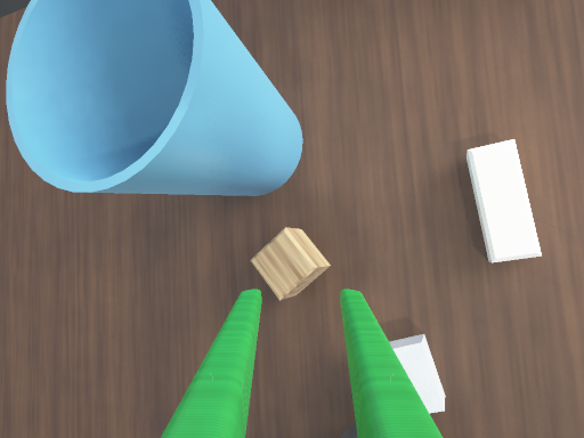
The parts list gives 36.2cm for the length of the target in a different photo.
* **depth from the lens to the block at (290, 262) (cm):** 17.4
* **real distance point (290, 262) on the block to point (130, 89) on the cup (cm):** 9.9
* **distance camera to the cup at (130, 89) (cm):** 16.5
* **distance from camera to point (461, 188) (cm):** 17.1
